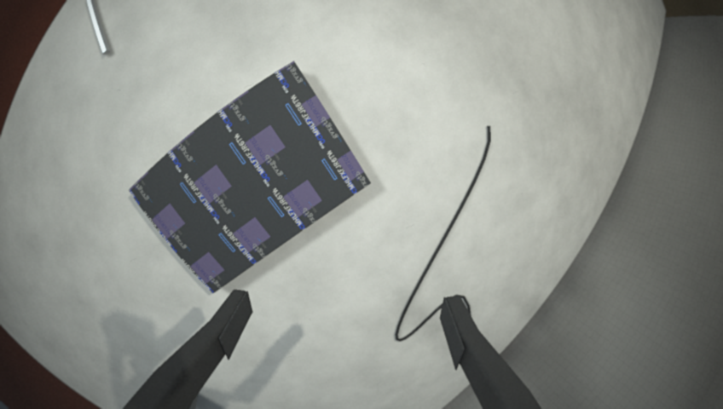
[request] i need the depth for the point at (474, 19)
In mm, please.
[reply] ~249 mm
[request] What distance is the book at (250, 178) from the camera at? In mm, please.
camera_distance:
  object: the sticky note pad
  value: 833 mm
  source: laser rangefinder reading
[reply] ~219 mm
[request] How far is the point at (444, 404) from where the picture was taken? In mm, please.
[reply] ~413 mm
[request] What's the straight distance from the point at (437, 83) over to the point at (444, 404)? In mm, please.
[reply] ~510 mm
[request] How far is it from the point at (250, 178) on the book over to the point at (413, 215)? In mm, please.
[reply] ~162 mm
